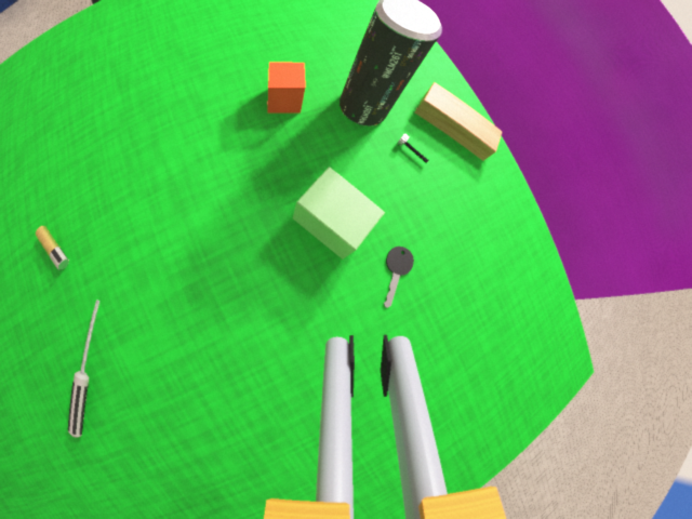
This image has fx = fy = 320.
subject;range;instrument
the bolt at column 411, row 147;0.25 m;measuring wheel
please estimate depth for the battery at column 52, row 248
The depth is 0.168 m.
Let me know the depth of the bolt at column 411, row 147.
0.25 m from the camera.
